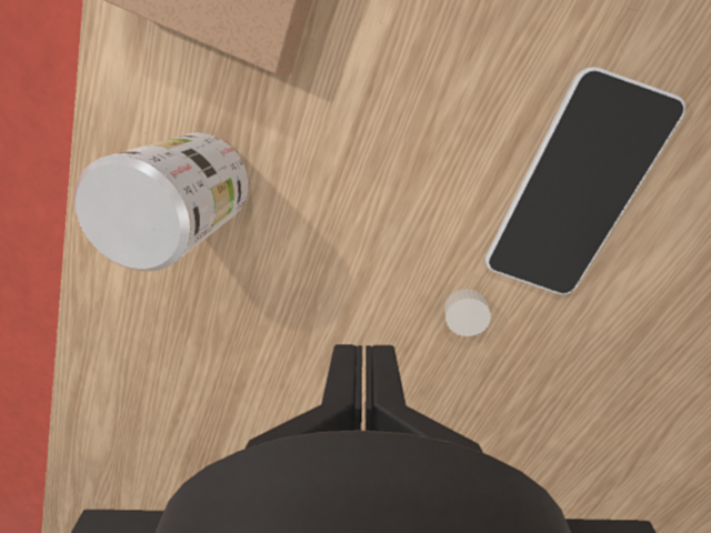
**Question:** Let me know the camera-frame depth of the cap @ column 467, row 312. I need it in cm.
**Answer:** 36.1 cm

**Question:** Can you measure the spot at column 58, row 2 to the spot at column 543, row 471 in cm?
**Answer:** 144.5 cm

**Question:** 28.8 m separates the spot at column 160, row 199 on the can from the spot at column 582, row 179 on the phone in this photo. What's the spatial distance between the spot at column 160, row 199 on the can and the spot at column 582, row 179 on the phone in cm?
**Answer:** Roughly 28.8 cm. The 28.8 m figure must have the wrong number or unit.

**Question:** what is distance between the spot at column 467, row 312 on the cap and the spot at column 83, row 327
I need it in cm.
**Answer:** 38.1 cm

